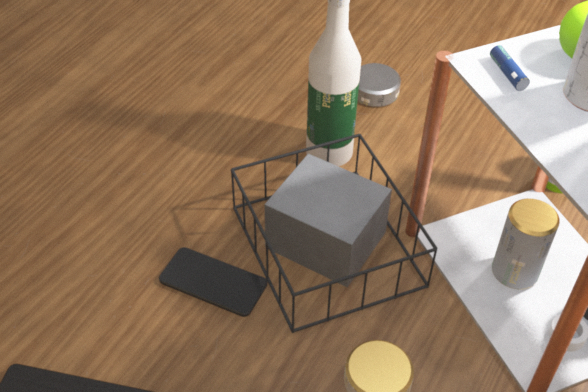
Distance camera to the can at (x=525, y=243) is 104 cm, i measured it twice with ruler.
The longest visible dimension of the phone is 14 cm.
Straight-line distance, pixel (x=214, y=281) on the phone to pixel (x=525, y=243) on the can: 42 cm.
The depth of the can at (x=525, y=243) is 104 cm.
